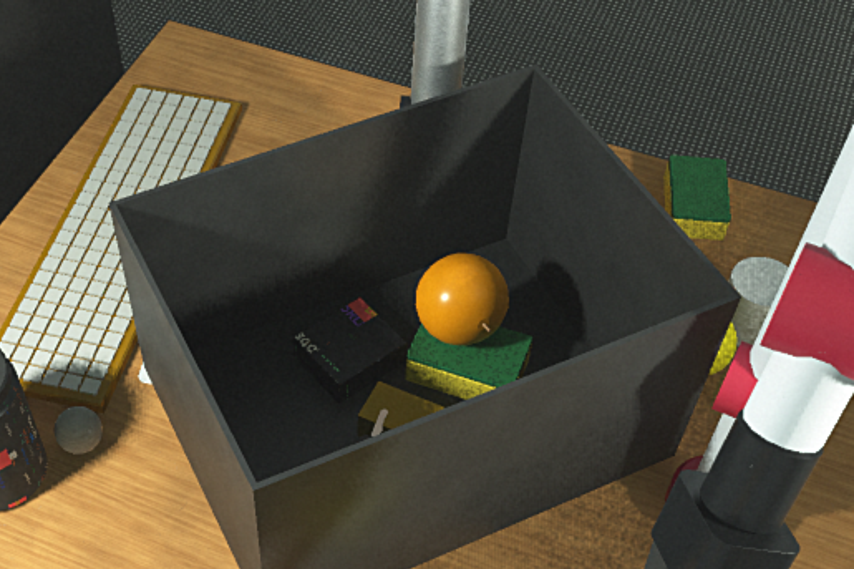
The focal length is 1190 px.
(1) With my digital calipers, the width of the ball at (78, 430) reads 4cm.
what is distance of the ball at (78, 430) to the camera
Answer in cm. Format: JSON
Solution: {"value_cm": 104.2}
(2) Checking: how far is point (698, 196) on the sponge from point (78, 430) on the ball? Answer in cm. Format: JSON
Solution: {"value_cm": 66.1}
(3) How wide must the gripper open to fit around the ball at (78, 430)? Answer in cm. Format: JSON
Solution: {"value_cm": 4}
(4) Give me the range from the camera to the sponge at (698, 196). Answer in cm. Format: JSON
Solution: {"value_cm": 121}
